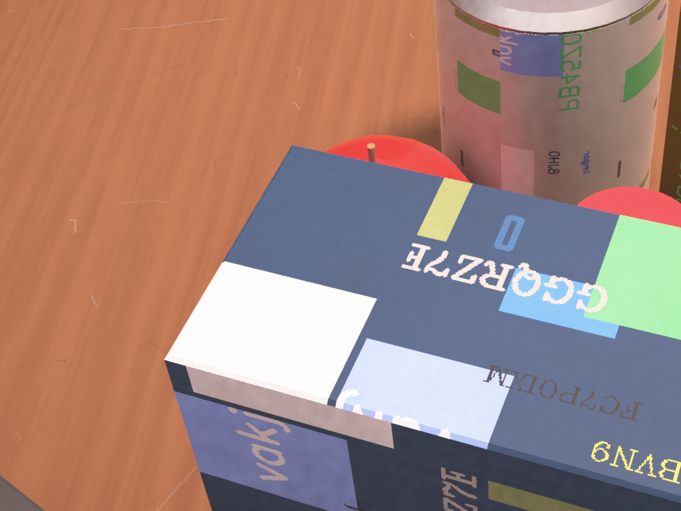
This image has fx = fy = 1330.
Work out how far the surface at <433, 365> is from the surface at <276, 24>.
They're about 36.2 cm apart.

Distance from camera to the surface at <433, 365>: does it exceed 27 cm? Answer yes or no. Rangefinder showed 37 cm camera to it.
Yes.

